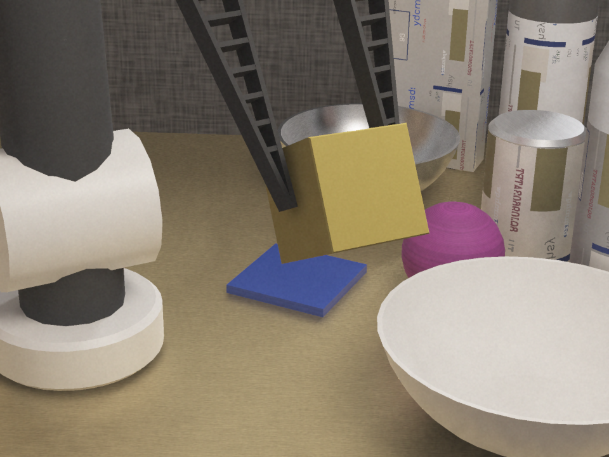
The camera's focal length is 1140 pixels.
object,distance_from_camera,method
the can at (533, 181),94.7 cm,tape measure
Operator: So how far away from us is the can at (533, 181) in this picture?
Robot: 94.7 cm
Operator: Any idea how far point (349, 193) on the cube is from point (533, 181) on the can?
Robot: 56.3 cm
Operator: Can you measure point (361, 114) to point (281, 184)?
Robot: 80 cm
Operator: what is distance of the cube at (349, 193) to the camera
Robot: 41.2 cm
